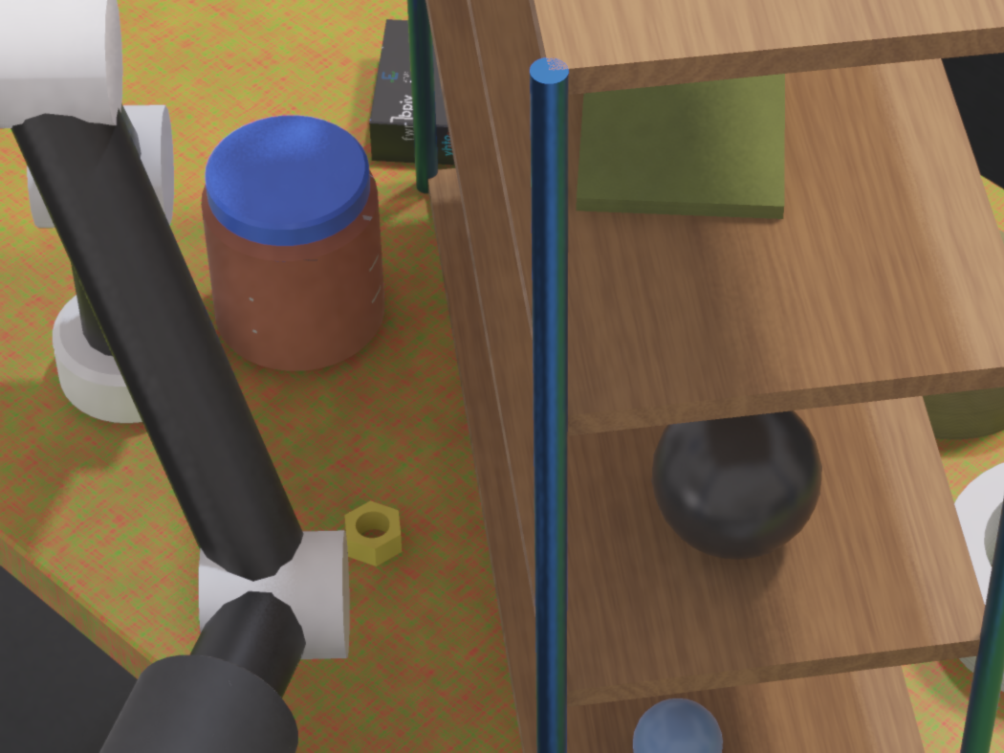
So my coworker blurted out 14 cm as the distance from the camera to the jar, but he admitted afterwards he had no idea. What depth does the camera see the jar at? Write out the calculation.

True size ≈ 8.4 cm
Edges: (208, 253), (379, 232)
Apparent size = √((379 - 208)² + (253 - 232)²) = 172 px
Focal length ≈ 3030 px
Depth = focal length × true size / apparent size = 3030 × 8.4 / 172 = 148.0 cm
